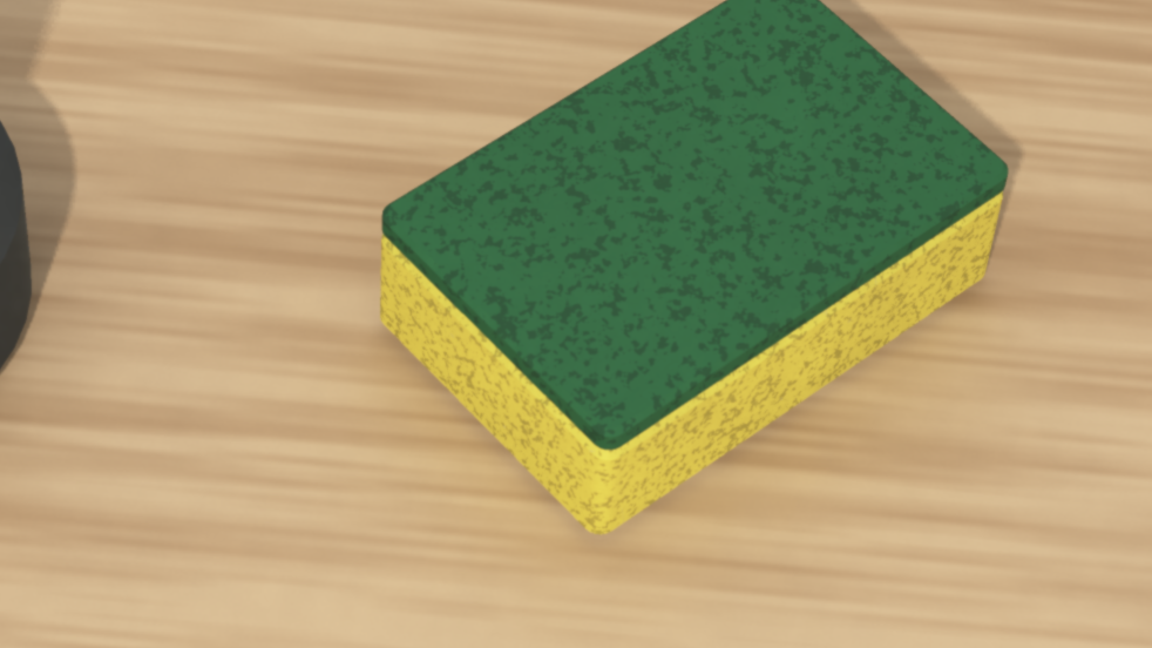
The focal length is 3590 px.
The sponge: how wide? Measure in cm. 7.2 cm
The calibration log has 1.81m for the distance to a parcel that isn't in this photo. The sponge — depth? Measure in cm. 65.1 cm
